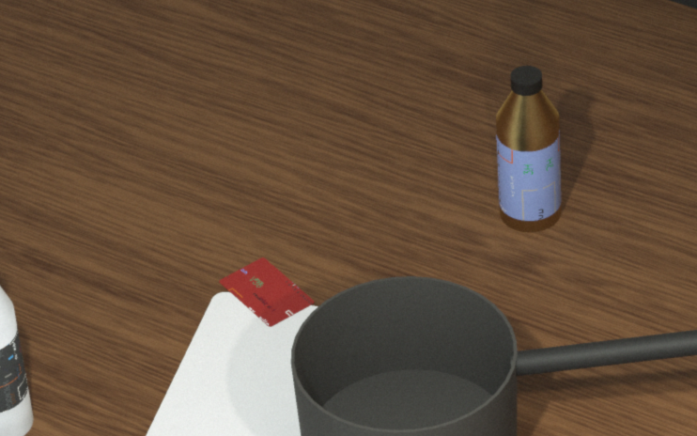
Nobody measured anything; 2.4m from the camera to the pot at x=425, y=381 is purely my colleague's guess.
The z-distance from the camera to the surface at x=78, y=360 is 2.9m.
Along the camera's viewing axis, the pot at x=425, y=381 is 2.9m out.
